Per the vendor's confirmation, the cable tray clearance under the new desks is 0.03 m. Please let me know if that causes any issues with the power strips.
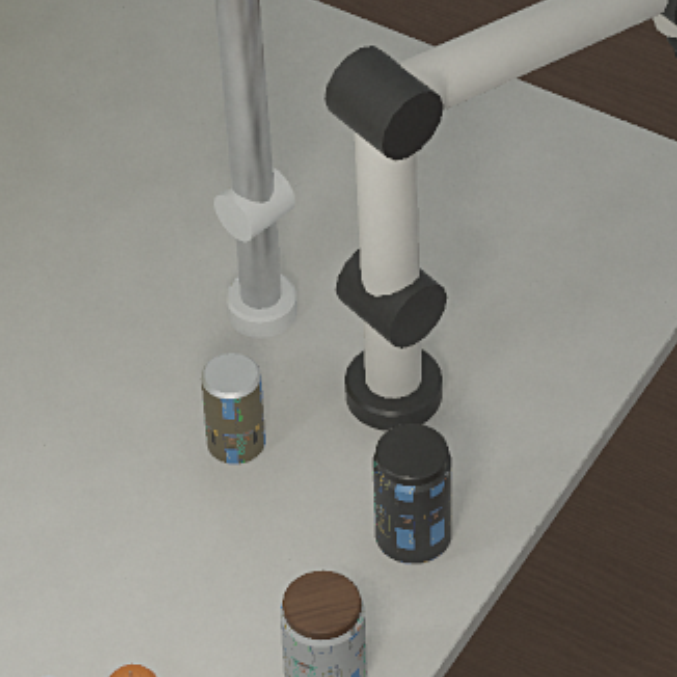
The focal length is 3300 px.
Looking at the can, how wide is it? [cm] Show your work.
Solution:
Distance from the camera ≈ 363.0 cm
Endpoints: (203, 411), (261, 406)
Size in the image = √((261 − 203)² + (411 − 406)²) = 58 px
Real size = distance from the camera × size in the image ÷ focal length = 363.0 × 58 ÷ 3300 = 6.4 cm
